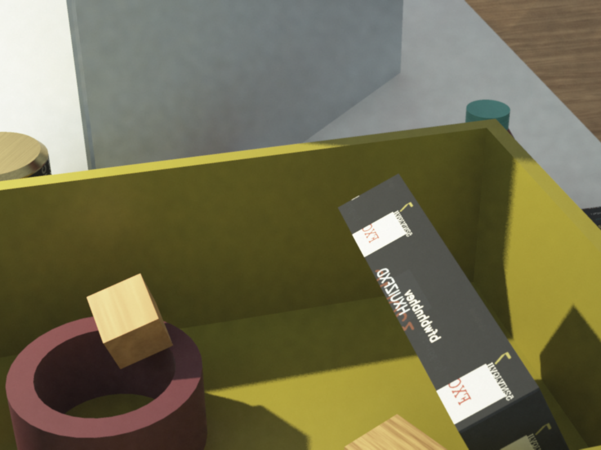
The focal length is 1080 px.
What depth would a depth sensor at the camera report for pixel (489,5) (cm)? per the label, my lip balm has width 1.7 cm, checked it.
362.4

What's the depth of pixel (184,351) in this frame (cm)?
59.9

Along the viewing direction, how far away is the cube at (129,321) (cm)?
57.8

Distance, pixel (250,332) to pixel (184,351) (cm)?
9.8

